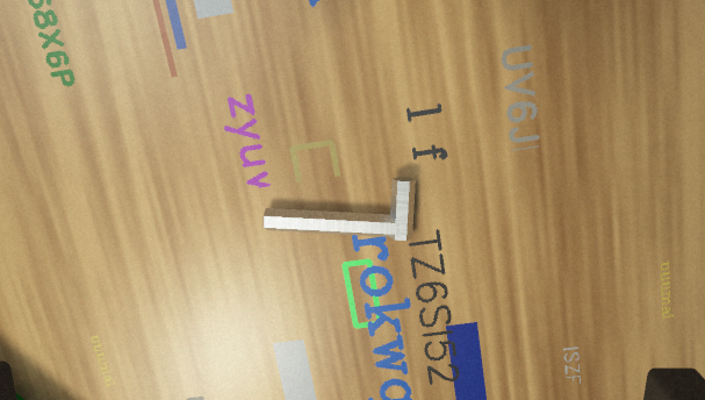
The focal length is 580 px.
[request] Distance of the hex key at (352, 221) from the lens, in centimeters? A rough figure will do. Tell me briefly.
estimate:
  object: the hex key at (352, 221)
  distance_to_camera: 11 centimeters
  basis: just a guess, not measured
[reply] Approximately 19 centimeters.
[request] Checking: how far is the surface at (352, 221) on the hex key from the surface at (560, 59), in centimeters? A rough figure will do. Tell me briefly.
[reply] About 8 centimeters.
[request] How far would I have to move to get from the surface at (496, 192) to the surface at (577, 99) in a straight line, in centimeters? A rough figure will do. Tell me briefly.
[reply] Close to 4 centimeters.
